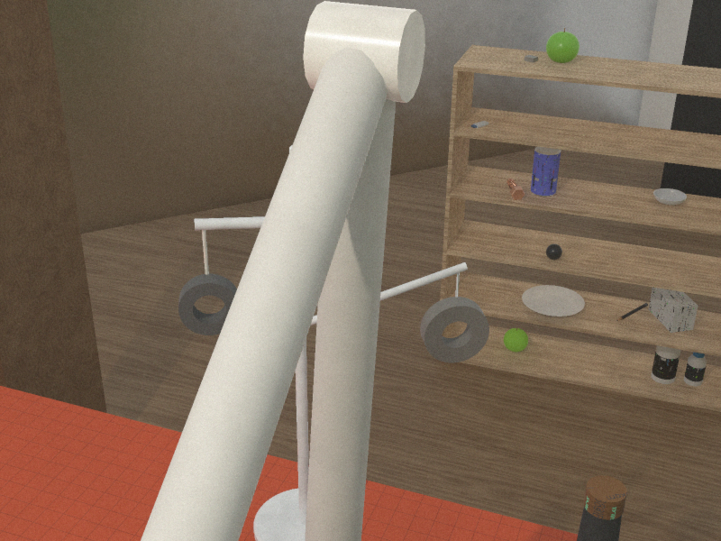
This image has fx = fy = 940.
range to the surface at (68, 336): 204.9 cm
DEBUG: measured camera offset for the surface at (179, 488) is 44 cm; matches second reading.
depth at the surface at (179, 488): 44 cm
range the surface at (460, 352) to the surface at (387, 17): 47.2 cm
